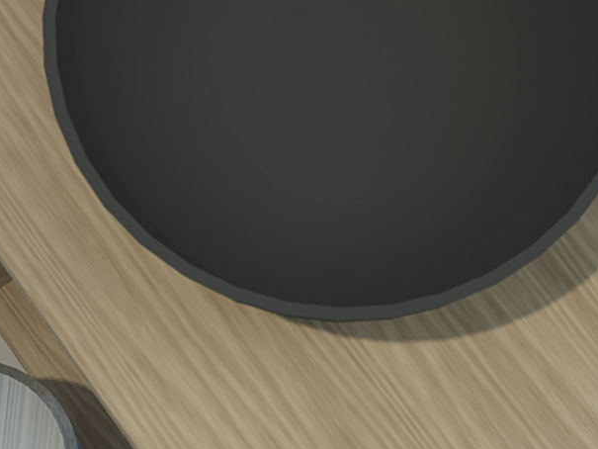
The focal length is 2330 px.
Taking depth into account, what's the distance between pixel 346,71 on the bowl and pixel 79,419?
~31.7 cm
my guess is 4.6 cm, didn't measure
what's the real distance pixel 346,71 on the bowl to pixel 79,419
Around 31.7 cm, point to point.
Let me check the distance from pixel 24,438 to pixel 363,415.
The distance is about 23.2 cm.
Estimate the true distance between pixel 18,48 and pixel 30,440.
Estimated: 21.3 cm.
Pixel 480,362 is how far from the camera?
Approximately 56.6 cm.
